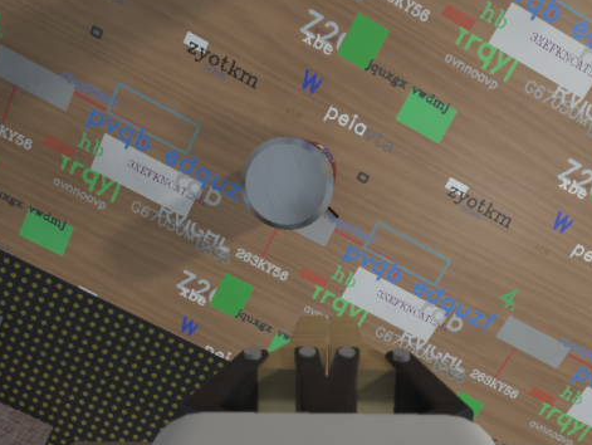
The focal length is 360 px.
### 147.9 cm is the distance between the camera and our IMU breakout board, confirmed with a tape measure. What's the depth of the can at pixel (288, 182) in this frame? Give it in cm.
The can at pixel (288, 182) has a depth from the camera of 20 centimeters.

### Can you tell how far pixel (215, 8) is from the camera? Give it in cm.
The range from the camera to pixel (215, 8) is 31.2 centimeters.

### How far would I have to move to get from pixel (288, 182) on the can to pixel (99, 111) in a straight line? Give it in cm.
Going straight from pixel (288, 182) on the can to pixel (99, 111) covers 23.7 centimeters.

